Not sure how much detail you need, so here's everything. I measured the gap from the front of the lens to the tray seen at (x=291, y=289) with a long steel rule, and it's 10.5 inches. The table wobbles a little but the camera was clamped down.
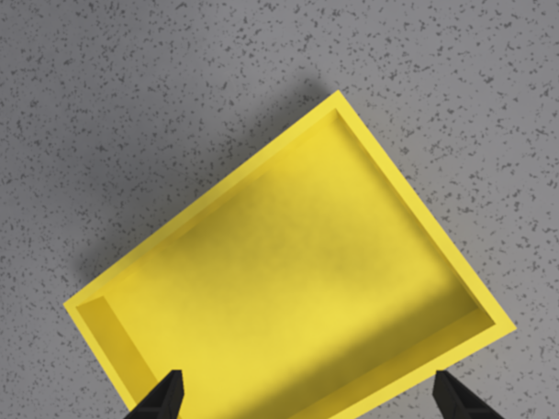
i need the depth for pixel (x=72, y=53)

approximately 11.8 inches

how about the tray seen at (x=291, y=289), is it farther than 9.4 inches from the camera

yes

